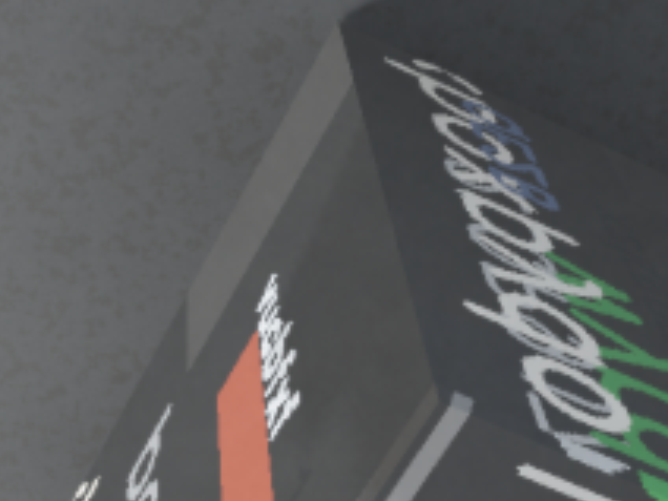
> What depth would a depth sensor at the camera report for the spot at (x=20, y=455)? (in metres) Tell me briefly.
It's 0.22 m away.
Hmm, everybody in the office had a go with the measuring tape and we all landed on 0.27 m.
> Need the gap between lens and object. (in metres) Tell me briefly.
Using the given value, 0.27 m.
